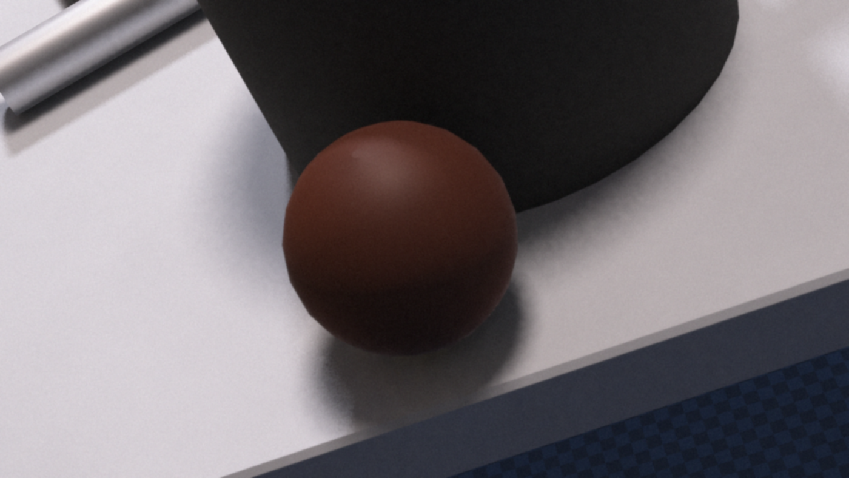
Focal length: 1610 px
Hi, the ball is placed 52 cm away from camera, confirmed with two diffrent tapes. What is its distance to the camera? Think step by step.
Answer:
Distance from the camera = 52.0 cm (given)
There's nothing to calculate: the depth is 52.0 cm.
